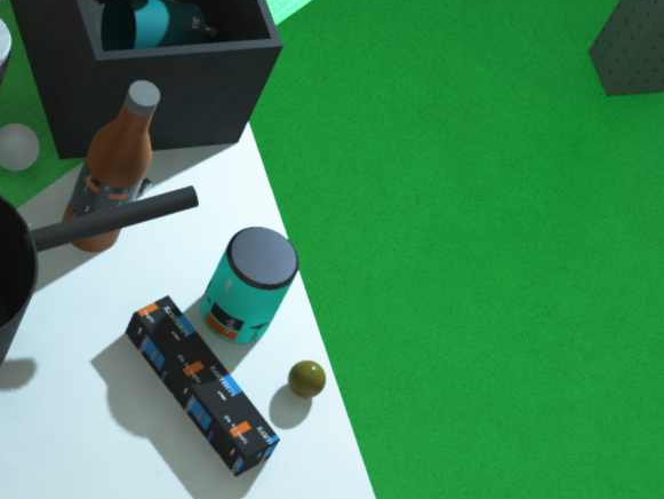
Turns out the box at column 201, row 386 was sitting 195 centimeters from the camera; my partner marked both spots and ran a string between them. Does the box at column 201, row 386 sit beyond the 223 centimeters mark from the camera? No.
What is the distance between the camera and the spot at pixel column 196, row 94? The depth is 204 centimeters.
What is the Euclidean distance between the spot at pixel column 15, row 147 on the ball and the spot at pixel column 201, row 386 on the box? 24 centimeters
